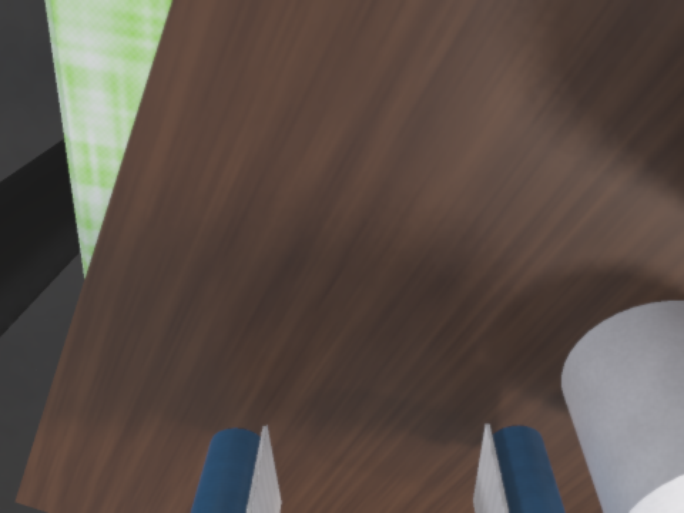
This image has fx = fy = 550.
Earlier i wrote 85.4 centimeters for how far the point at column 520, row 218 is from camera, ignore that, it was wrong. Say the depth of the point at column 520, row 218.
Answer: 8.1 centimeters.
